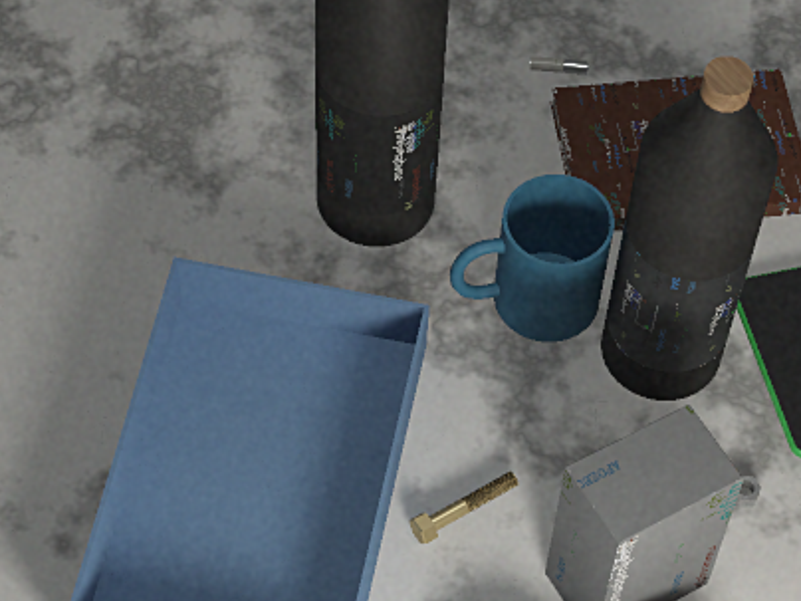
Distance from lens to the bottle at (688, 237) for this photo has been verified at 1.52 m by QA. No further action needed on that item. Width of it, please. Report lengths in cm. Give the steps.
Distance: about 152.0 cm (from the question)
Edge pixels: (627, 212), (754, 243)
Span in pixels = sqrt((754 - 627)^2 + (243 - 212)^2) = 131 px
Focal length: about 2240 px
Actual span = distance * span in pixels / focal length = 152.0 * 131 / 2240 = 8.9 cm
